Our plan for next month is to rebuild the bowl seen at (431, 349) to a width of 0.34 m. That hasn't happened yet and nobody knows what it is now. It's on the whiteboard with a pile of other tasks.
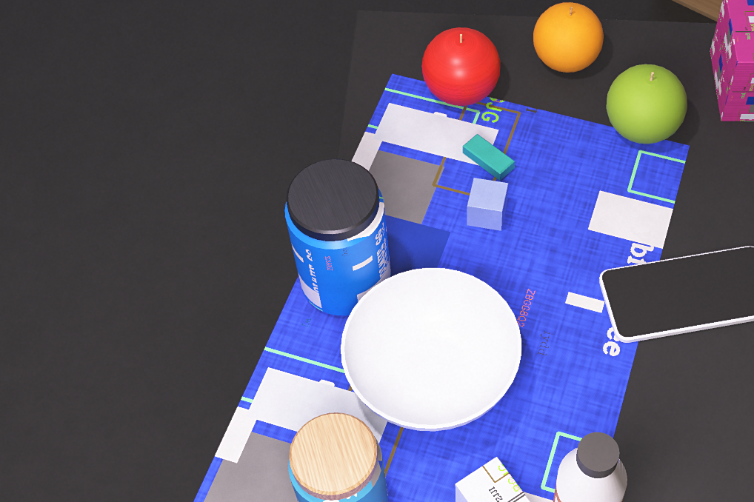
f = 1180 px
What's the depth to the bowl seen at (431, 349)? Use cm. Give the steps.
True size ~ 15.6 cm
Edge pixels: (341, 349), (521, 349)
Size in pixels = 521 - 341 = 180 px
Distance from the camera = focal length * true size / size in pixels = 1180 * 15.6 / 180 = 102.3 cm
